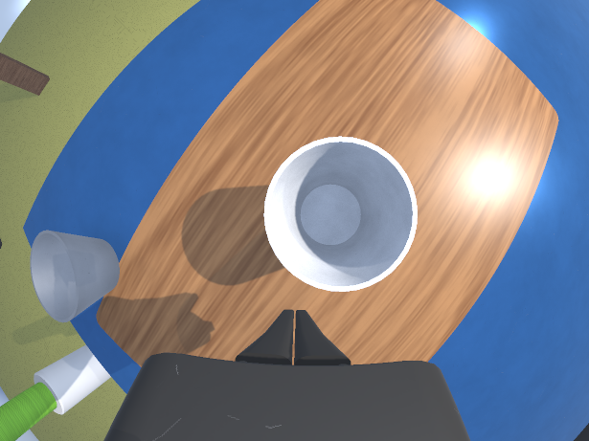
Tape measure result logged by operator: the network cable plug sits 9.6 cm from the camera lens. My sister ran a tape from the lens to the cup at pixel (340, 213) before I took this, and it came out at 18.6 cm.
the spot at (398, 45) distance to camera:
18.3 cm
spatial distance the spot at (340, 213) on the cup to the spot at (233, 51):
16.6 cm
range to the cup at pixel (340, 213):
18.6 cm
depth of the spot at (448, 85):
18.1 cm
